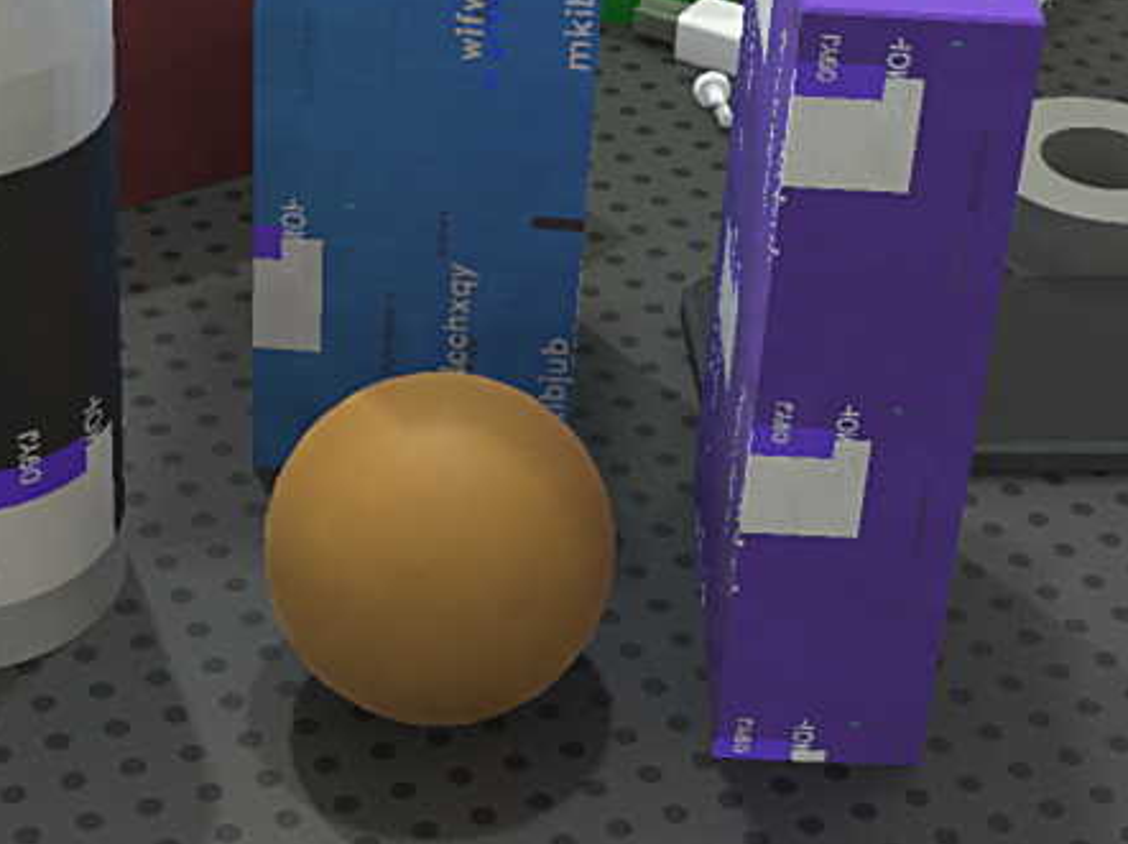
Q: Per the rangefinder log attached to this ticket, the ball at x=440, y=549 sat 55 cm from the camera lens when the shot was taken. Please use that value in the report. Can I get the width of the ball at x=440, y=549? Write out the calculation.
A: Distance from the camera ≈ 55.0 cm (as stated)
Edge pixels: (264, 549), (613, 549)
Size in the image = 613 - 264 = 349 px
Focal length ≈ 2790 px
True size = distance from the camera * size in the image / focal length = 55.0 * 349 / 2790 = 6.9 cm
